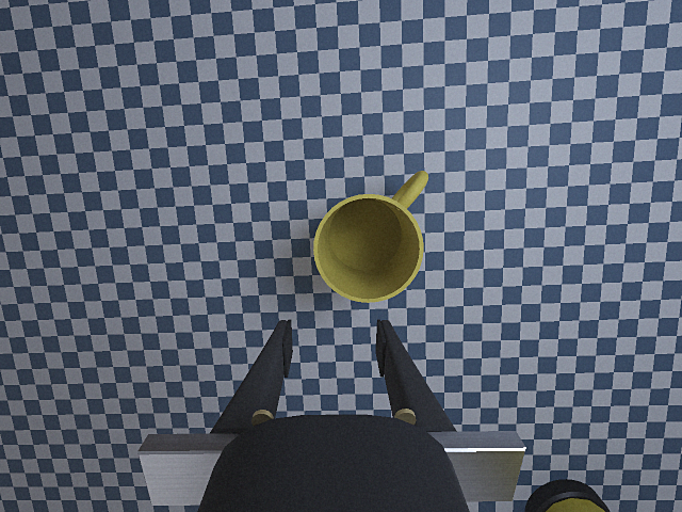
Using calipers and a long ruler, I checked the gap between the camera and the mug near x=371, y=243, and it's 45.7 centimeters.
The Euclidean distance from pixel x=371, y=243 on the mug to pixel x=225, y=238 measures 20.7 centimeters.
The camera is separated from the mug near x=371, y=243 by 45.7 centimeters.
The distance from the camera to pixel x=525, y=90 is 42 centimeters.
